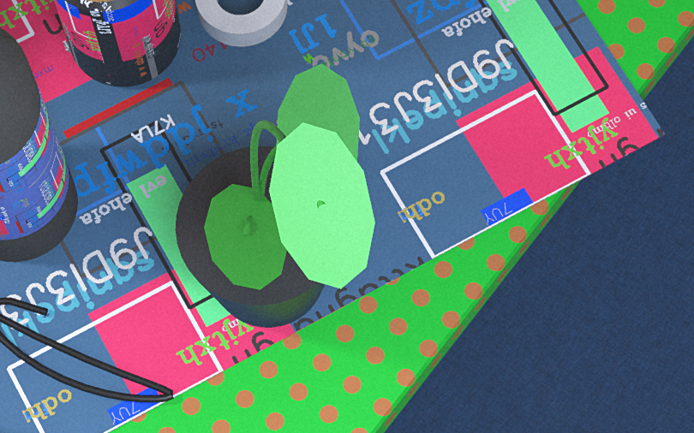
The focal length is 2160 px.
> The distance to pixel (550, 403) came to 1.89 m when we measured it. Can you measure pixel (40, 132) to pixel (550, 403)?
0.92 m
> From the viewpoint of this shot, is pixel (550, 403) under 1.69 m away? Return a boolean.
false
